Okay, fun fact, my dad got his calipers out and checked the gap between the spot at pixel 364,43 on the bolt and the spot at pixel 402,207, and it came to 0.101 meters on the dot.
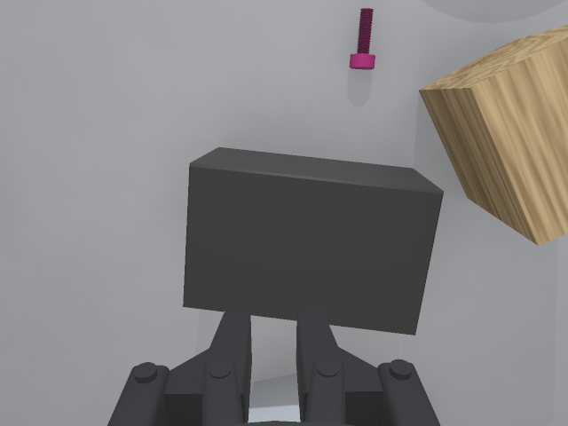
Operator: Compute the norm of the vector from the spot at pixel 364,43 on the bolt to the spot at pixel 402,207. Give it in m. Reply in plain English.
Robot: The spot at pixel 364,43 on the bolt and the spot at pixel 402,207 are 0.101 meters apart.
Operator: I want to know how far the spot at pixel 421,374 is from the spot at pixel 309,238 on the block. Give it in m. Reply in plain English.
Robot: The segment joining the spot at pixel 309,238 on the block and the spot at pixel 421,374 has a length of 0.16 meters.
